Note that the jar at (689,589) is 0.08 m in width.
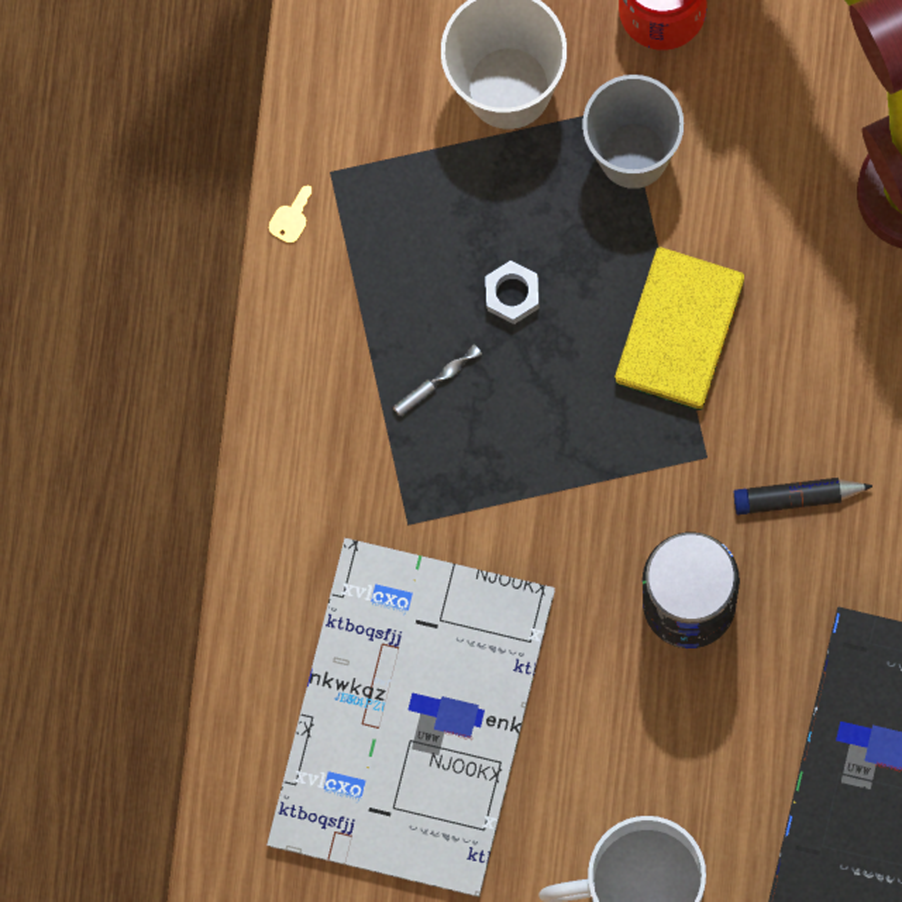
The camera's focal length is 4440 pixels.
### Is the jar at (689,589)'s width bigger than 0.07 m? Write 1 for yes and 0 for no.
1

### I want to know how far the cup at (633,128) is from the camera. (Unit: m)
4 m

